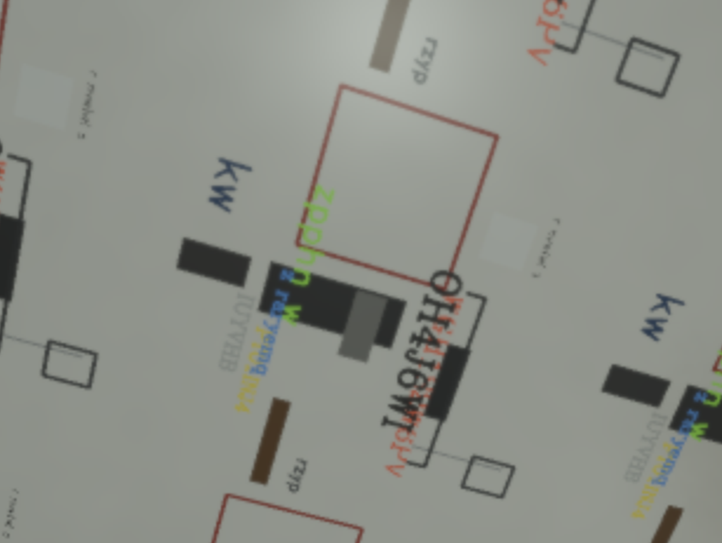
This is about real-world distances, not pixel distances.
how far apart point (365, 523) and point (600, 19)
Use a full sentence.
Measured in 3D, the distance from point (365, 523) to point (600, 19) is 10.4 cm.
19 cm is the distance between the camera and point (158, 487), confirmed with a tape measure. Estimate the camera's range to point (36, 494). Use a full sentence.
Seen from the camera, point (36, 494) lies at a depth of 19.1 cm.
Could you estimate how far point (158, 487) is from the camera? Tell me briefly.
The depth of point (158, 487) is 19 cm.
